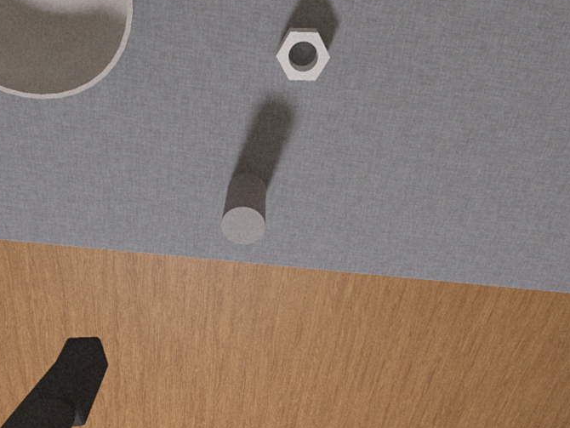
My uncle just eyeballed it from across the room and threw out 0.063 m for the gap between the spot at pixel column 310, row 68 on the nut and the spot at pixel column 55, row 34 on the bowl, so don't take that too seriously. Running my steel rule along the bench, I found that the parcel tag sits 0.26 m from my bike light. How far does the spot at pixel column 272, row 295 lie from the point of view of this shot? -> The camera is separated from the spot at pixel column 272, row 295 by 1.492 m.
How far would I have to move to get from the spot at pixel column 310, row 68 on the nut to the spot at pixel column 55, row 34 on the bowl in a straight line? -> Taking depth into account, the spot at pixel column 310, row 68 on the nut and the spot at pixel column 55, row 34 on the bowl are 0.176 m apart.
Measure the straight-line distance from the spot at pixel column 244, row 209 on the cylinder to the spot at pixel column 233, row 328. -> In the real scene, the spot at pixel column 244, row 209 on the cylinder and the spot at pixel column 233, row 328 are separated by 1.261 m, point to point.
